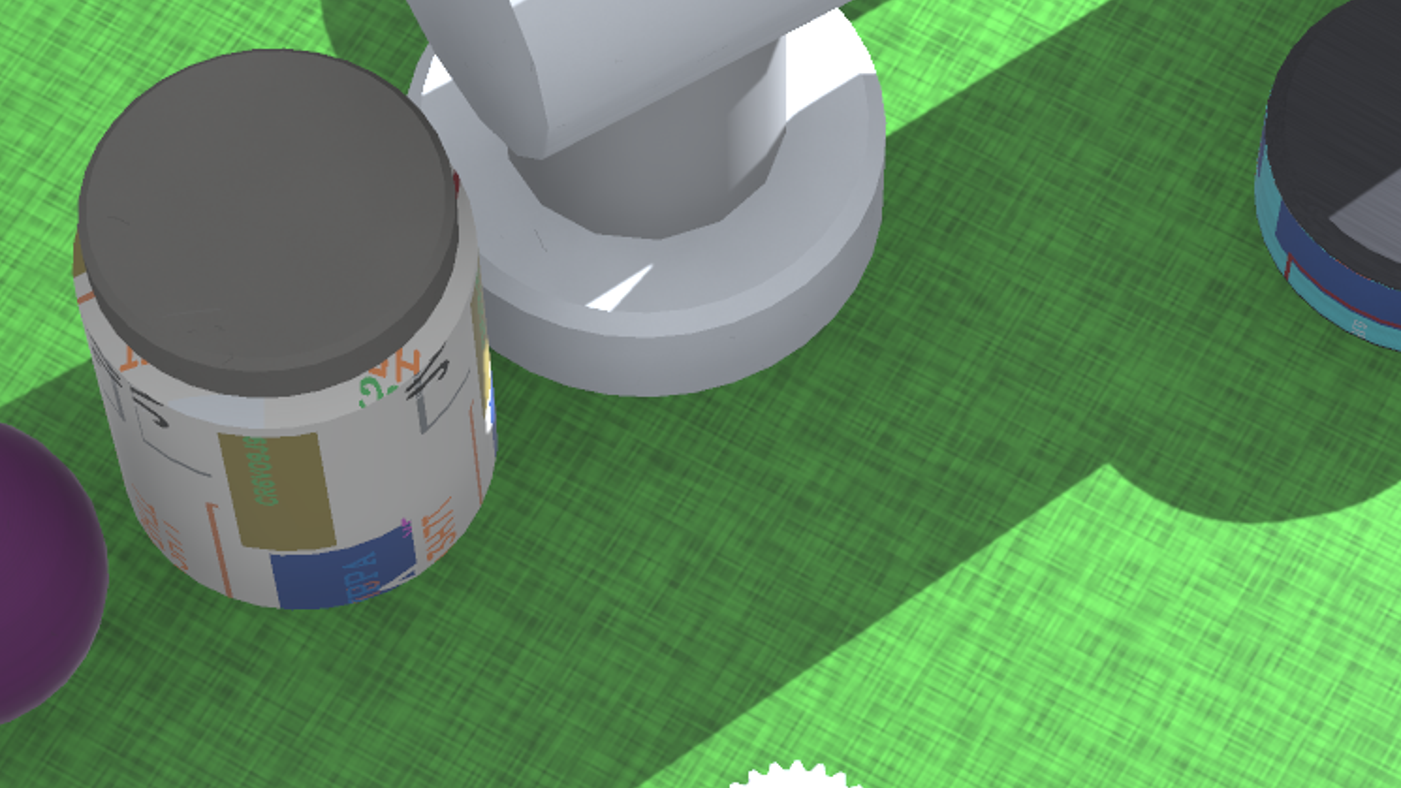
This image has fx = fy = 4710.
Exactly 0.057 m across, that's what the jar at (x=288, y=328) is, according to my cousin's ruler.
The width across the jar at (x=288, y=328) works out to 0.057 m.
